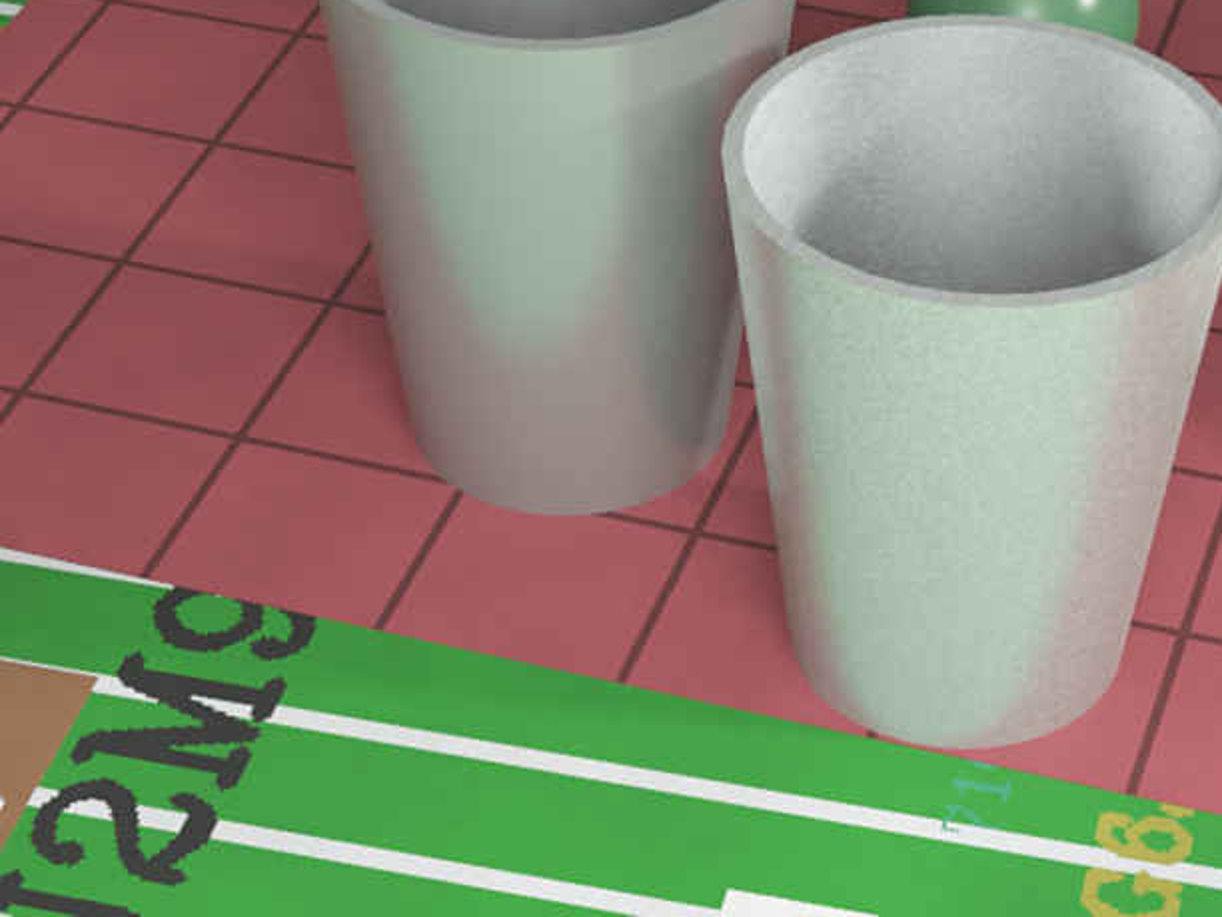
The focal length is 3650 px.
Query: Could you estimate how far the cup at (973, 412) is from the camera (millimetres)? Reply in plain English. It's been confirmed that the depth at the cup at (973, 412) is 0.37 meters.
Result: The range from the camera to the cup at (973, 412) is 370 mm.
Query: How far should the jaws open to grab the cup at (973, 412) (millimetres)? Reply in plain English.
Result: Edge to edge, the cup at (973, 412) spans 48 mm.
